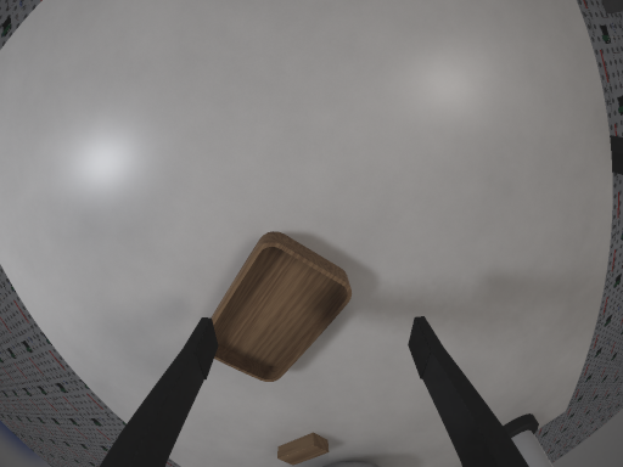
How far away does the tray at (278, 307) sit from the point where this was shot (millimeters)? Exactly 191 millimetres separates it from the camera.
191 mm.
